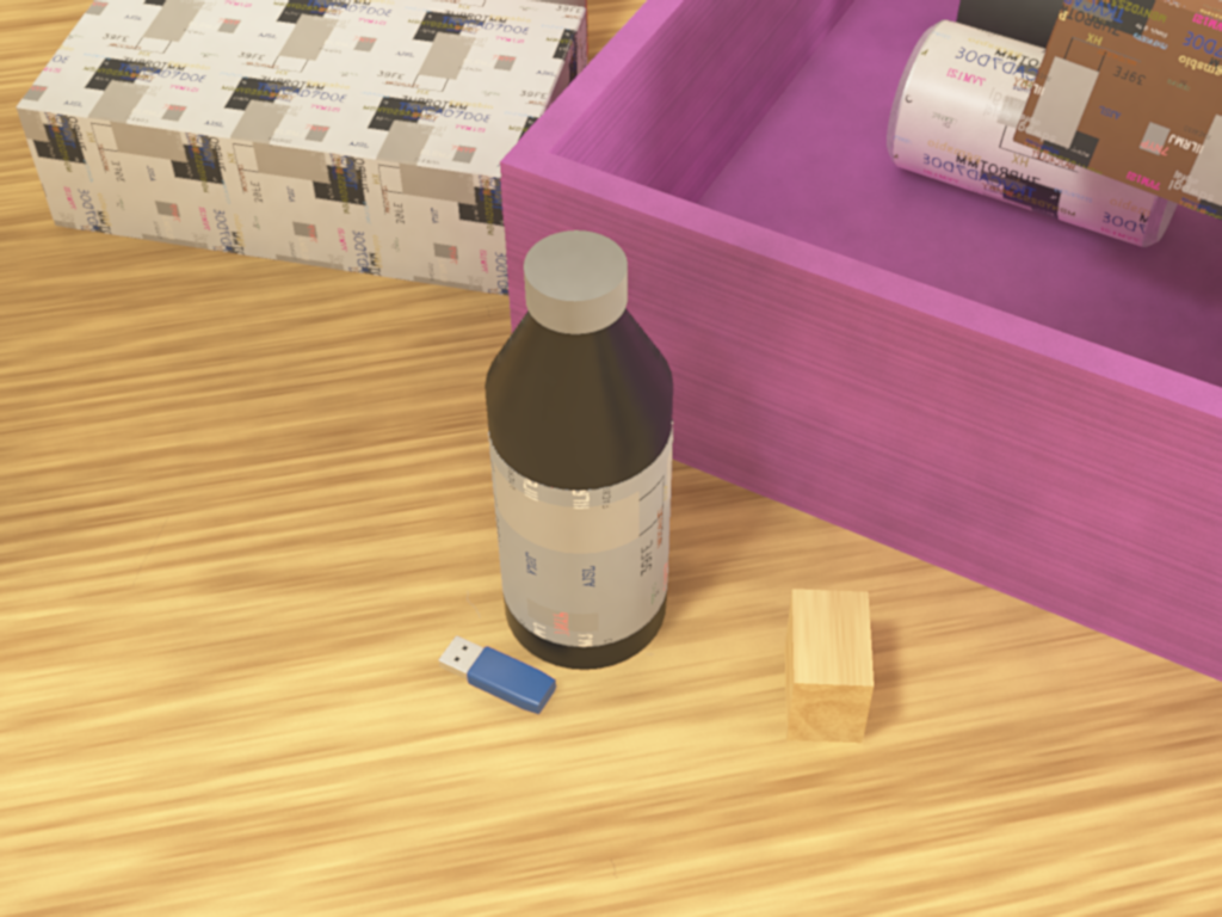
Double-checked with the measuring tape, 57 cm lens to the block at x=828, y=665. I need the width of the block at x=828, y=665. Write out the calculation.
Distance from the camera ≈ 57.0 cm, as given
Edges: (785, 665), (871, 665)
Span in pixels = 871 - 785 = 86 px
Focal length ≈ 1700 px
True span = distance from the camera × span in pixels / focal length = 57.0 × 86 / 1700 = 2.9 cm
